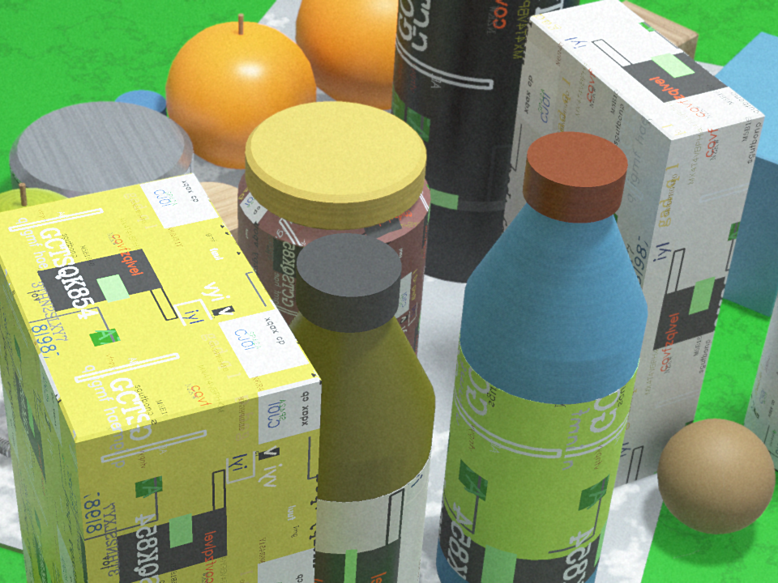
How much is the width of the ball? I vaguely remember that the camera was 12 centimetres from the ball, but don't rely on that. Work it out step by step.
Distance: about 58.8 cm
Opposite edges: (657, 476), (774, 476)
Span in pixels = 774 - 657 = 117 px
Focal length: about 1600 px
True span = distance * span in pixels / focal length = 58.8 * 117 / 1600 = 4.3 cm
